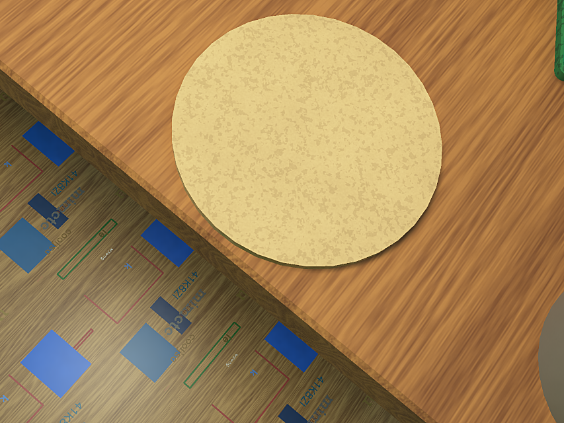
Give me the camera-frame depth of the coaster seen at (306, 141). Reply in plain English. Close to 22.4 cm.
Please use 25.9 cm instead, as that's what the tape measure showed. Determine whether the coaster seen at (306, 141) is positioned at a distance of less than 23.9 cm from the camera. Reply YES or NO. NO
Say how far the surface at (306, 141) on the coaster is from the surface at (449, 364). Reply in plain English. 10.3 cm
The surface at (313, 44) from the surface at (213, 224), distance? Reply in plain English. I get 9.1 cm.
